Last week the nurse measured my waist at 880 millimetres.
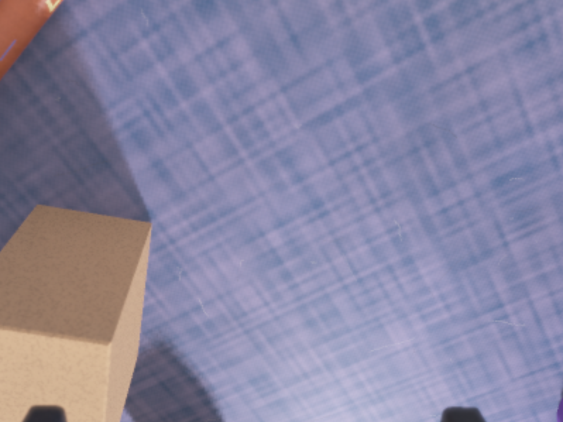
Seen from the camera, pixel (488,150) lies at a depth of 215 millimetres.
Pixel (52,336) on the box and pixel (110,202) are 76 millimetres apart.
